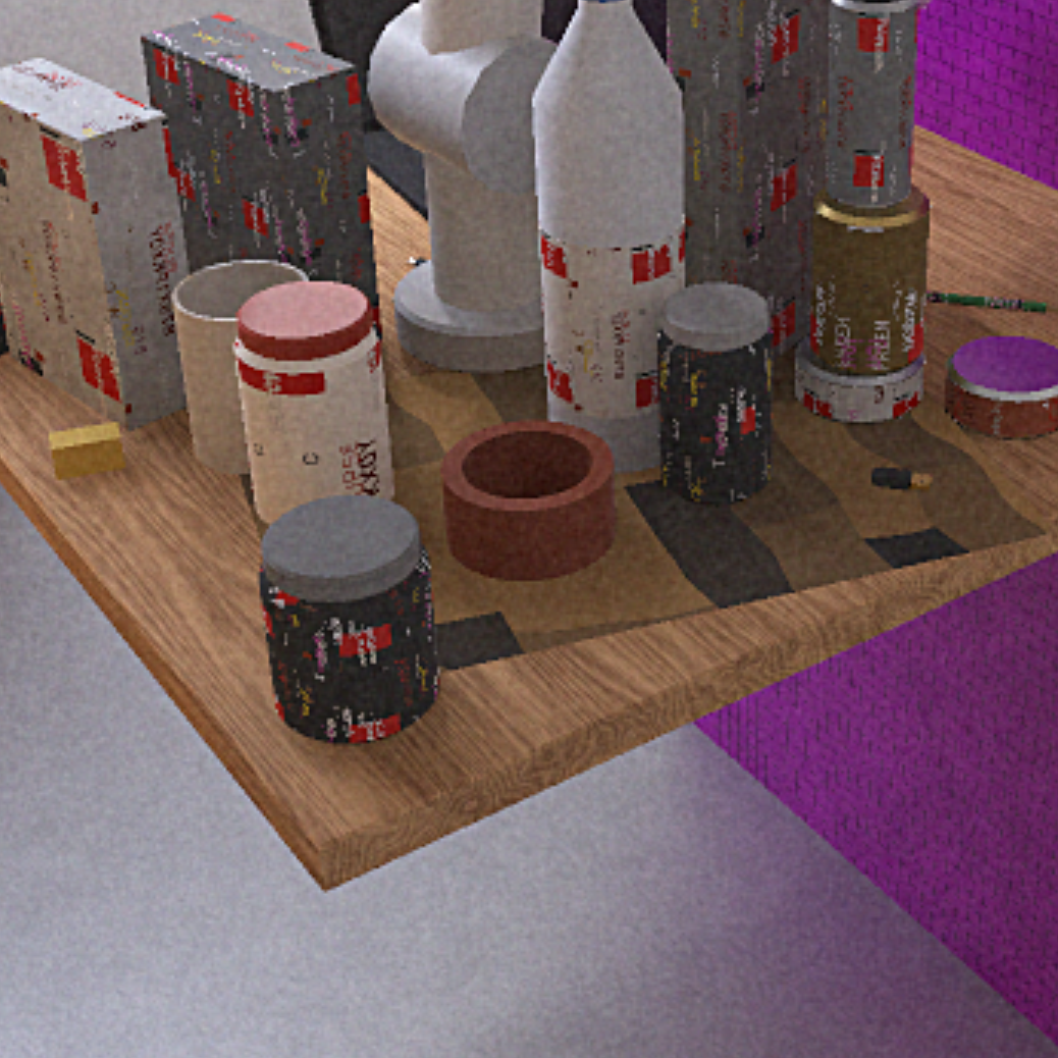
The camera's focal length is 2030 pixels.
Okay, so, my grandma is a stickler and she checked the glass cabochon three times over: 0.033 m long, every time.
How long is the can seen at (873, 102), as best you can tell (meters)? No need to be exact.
0.13 m
